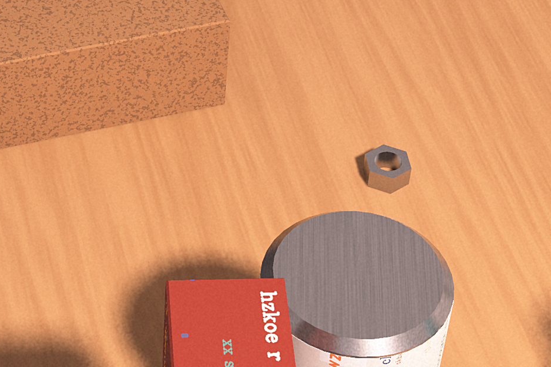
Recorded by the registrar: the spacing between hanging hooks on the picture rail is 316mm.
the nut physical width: 21mm.
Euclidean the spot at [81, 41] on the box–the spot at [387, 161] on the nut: 151mm.
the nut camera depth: 796mm.
